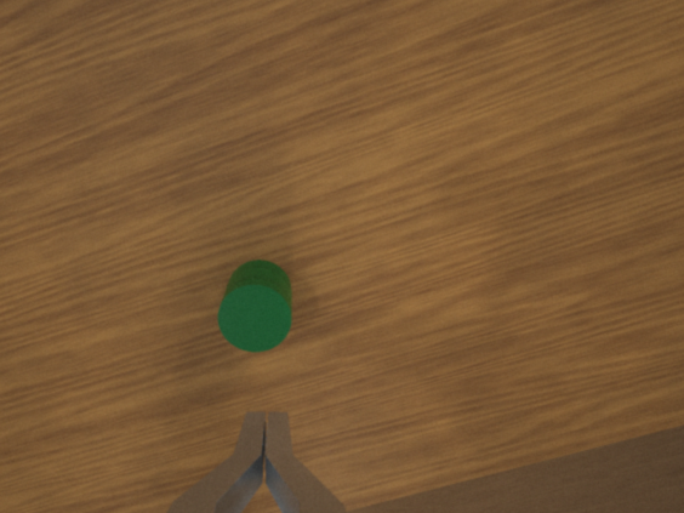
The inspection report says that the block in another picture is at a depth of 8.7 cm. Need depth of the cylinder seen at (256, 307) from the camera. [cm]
~27.2 cm

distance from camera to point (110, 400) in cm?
~33.4 cm

